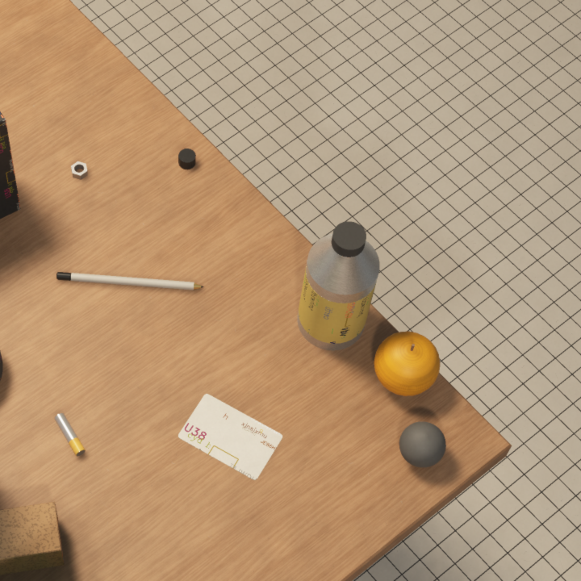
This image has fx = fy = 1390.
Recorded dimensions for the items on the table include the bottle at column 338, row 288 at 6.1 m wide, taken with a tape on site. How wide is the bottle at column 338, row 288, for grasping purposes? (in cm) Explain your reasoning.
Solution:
6.1 m can't be right, so I'll go by the picture.
Depth ≈ 128.8 cm
Edges: (304, 277), (373, 294)
Span in pixels = √((373 − 304)² + (294 − 277)²) = 71 px
Real span = depth × span in pixels ÷ focal length = 128.8 × 71 ÷ 1390 = 6.6 cm
